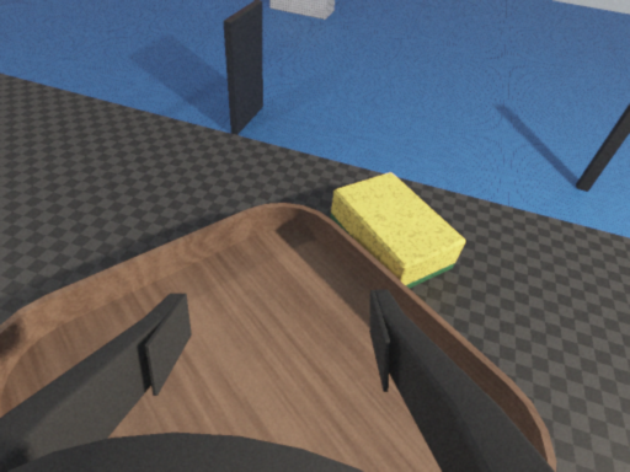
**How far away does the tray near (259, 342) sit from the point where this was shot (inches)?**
Around 9.9 inches.

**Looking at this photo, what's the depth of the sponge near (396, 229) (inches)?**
Around 11.5 inches.

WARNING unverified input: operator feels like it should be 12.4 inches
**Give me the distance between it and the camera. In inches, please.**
Around 11.5 inches.

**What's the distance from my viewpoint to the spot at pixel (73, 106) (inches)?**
Around 16.8 inches.

